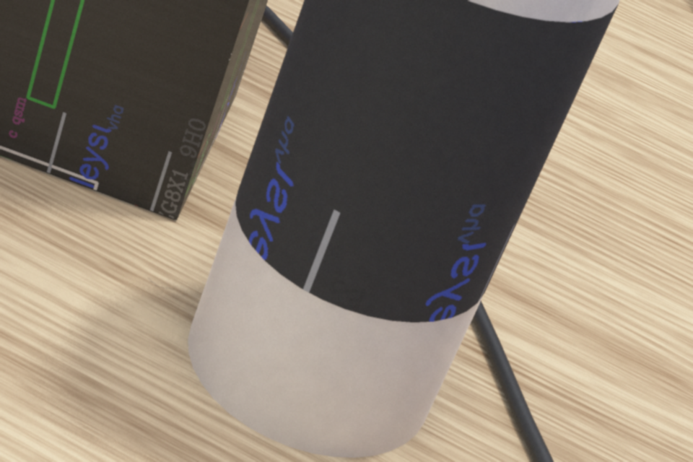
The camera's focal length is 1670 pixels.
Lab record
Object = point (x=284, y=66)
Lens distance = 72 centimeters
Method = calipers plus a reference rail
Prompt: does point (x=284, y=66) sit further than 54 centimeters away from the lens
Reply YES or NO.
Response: YES.

